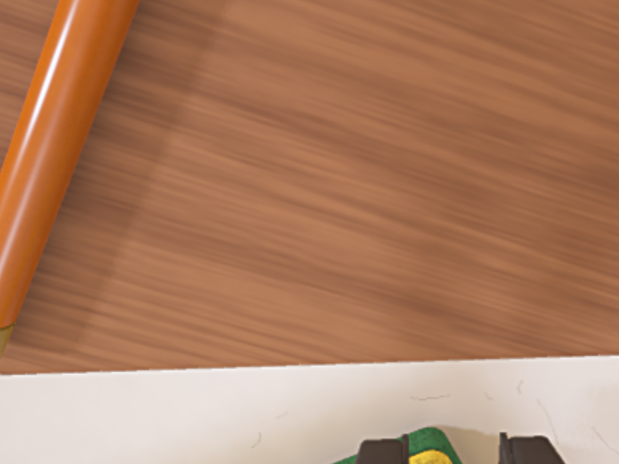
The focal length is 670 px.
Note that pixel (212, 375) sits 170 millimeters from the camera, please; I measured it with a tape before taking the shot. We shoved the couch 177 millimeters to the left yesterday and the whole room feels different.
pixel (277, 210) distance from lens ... 150 millimeters
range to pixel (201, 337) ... 166 millimeters
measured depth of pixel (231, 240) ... 154 millimeters
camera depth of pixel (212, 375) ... 170 millimeters
